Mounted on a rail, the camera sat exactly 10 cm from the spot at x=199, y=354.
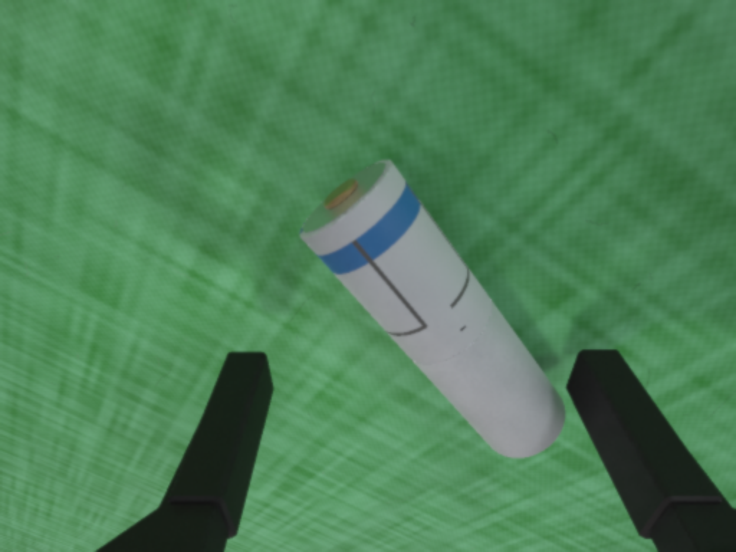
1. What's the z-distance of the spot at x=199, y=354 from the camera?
10 cm.
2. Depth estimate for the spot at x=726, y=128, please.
About 5.4 cm.
